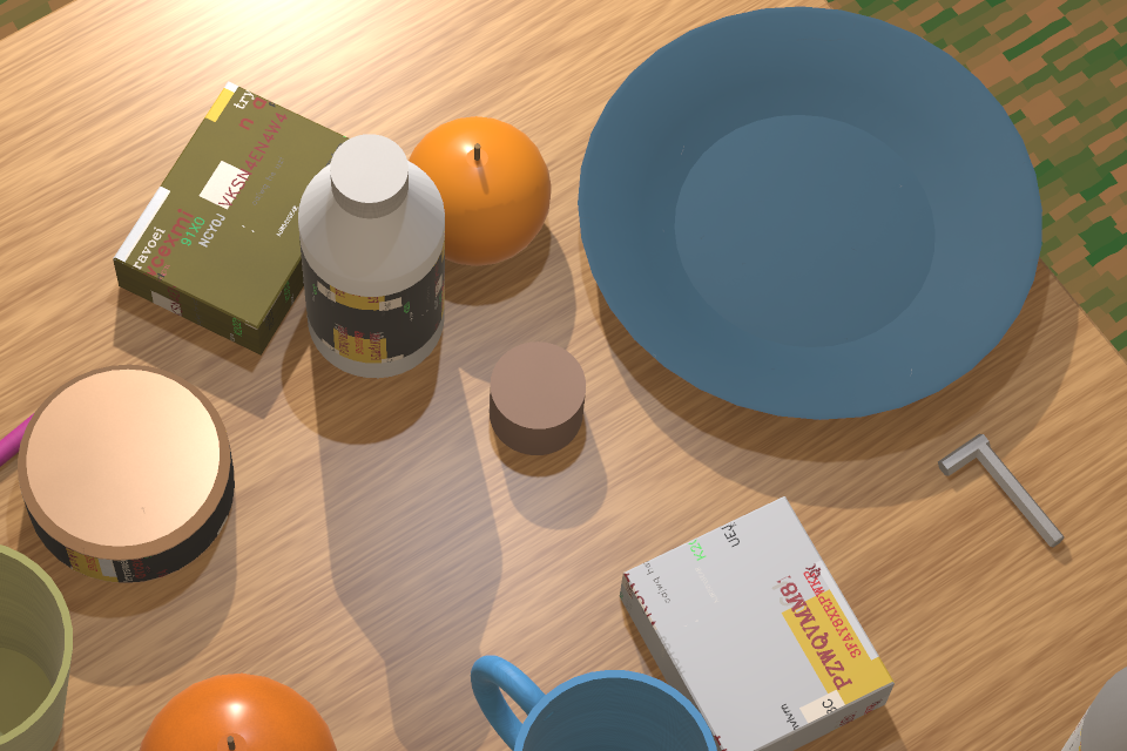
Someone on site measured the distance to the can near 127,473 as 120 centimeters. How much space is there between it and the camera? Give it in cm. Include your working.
Depth = 120.0 cm (from the question)
There's nothing to calculate: the depth is 120.0 cm.
